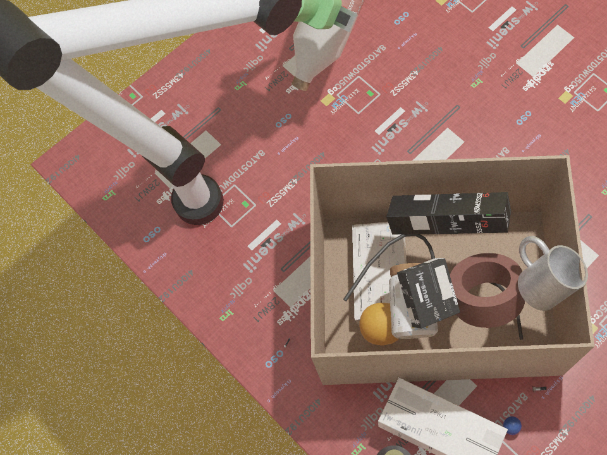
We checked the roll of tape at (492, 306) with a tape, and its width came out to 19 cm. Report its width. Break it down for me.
Physical size: about 19.0 cm (as stated)
No estimate is needed, so the answer is 19.0 cm.
